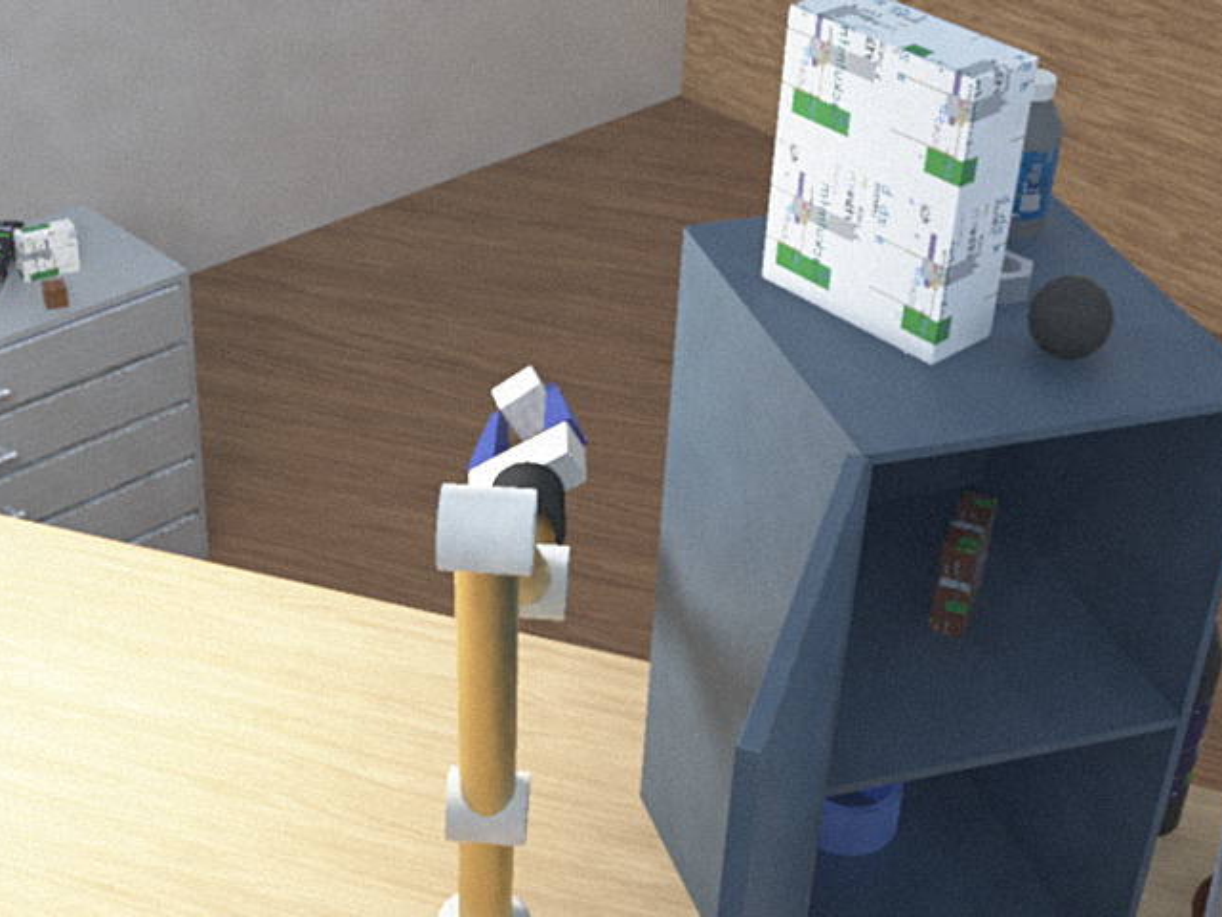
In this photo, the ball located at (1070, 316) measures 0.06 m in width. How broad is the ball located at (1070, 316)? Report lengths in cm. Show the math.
True span = 6.0 cm, as given
So the width is 6.0 cm.
